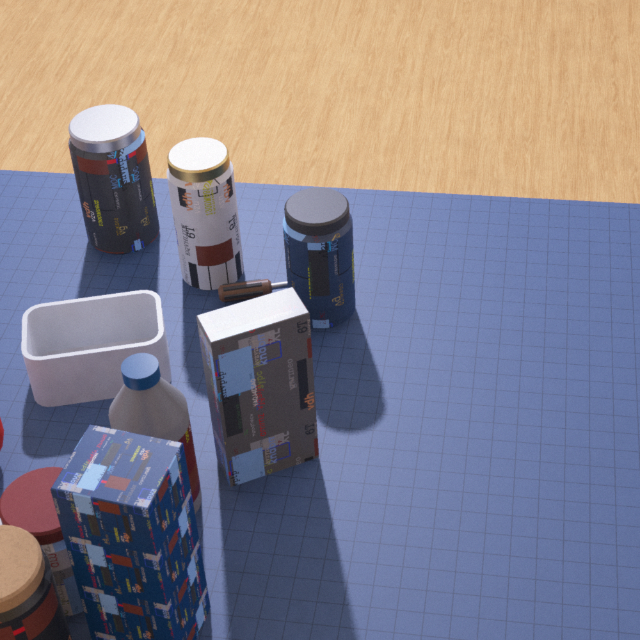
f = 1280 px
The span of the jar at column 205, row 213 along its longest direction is 6.3 inches.
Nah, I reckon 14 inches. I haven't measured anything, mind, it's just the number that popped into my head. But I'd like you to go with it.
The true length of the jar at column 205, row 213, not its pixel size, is 6.3 inches.
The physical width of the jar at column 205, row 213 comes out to 2.6 inches.
